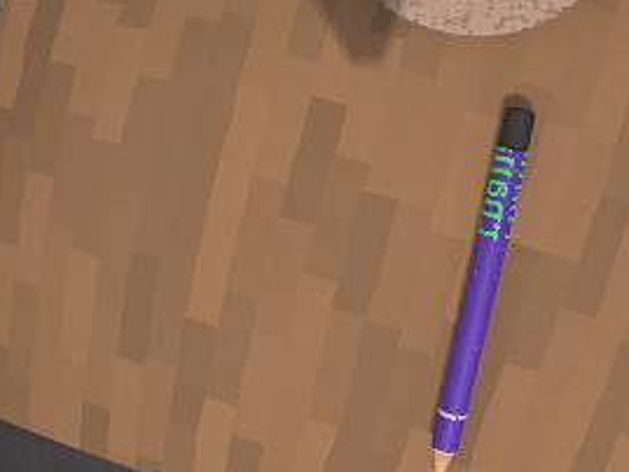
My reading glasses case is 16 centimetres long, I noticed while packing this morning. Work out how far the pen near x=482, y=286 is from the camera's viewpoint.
roughly 20.1 centimetres

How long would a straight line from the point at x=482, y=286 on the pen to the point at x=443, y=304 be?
roughly 1.8 centimetres

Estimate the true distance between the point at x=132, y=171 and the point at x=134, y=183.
roughly 0.4 centimetres

